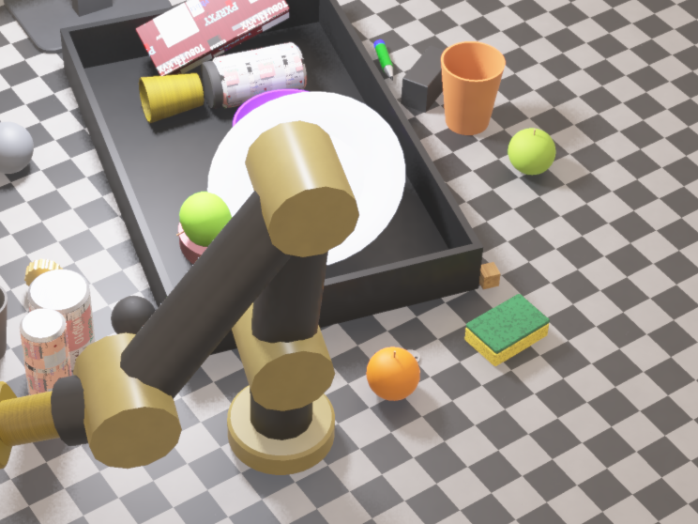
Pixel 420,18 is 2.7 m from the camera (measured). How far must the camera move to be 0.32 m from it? 2.38 m
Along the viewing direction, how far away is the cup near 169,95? approximately 2.47 m
